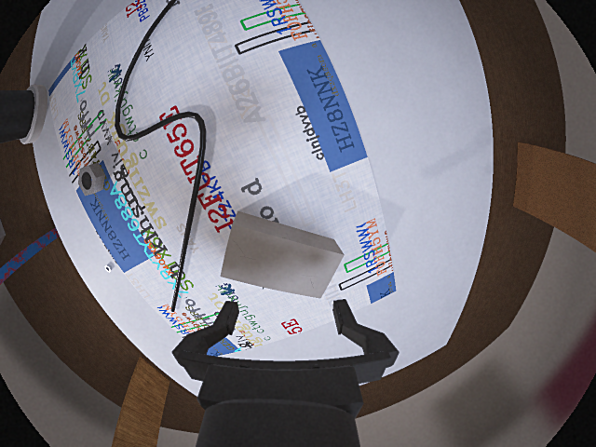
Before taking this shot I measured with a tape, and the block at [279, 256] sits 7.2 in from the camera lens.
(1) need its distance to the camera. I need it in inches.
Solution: 7.2 in
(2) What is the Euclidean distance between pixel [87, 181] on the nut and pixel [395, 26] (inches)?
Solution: approx. 15.3 in
